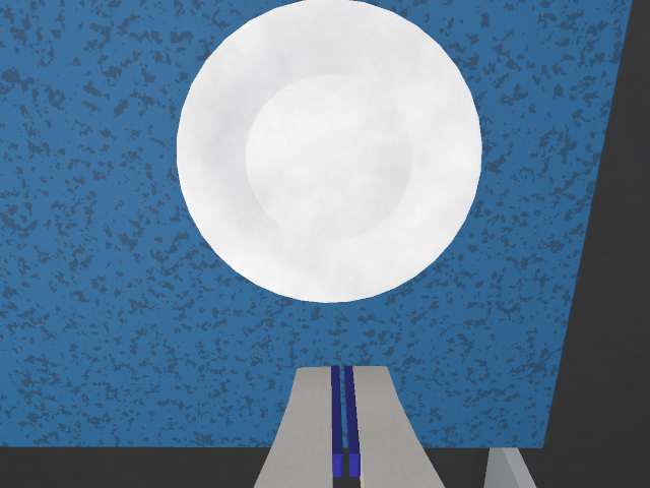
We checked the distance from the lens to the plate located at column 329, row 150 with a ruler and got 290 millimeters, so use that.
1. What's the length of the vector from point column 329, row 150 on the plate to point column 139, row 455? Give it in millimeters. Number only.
1175
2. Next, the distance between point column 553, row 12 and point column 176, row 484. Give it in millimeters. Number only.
1315
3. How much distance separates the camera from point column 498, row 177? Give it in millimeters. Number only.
298
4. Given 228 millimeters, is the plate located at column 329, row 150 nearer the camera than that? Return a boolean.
False
